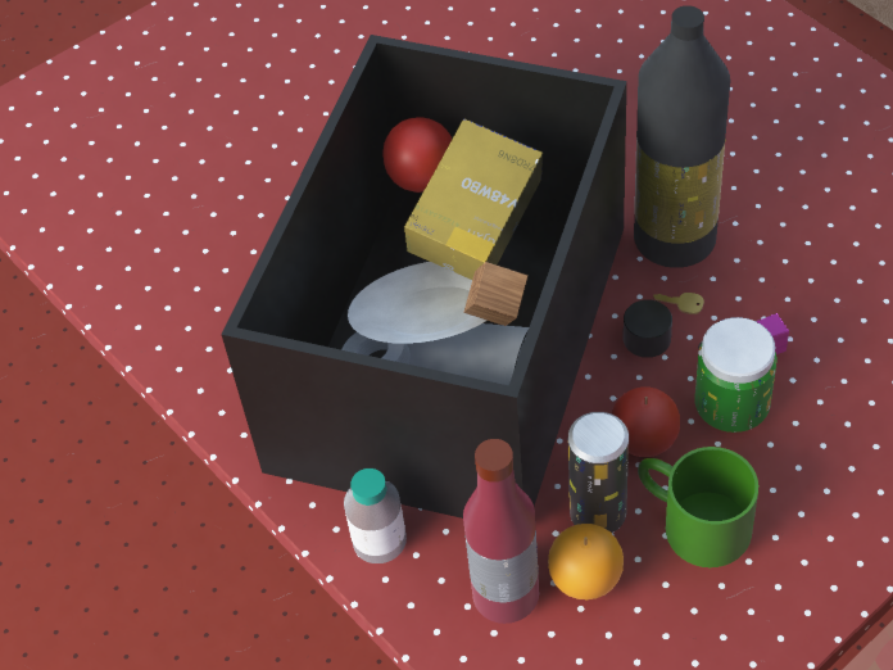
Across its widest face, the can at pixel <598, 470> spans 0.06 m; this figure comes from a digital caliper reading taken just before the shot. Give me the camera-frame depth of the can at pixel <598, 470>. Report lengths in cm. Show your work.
Physical size = 6.0 cm (from the question)
Edge pixels: (569, 472), (626, 472)
Apparent size = 626 - 569 = 57 px
Focal length ≈ 1650 px
Depth = focal length * physical size / apparent size = 1650 * 6.0 / 57 = 173.7 cm
